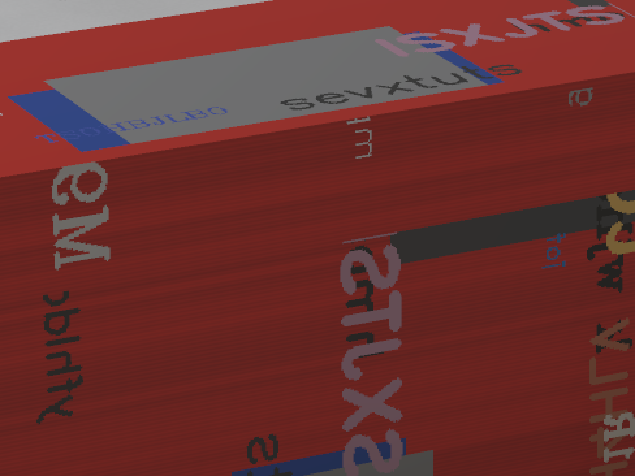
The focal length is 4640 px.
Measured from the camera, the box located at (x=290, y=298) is 26.5 inches away.
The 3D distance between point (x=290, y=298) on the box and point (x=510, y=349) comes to 1.5 inches.
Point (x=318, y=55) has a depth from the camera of 27.5 inches.
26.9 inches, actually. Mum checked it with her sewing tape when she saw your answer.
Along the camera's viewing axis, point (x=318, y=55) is 26.9 inches out.
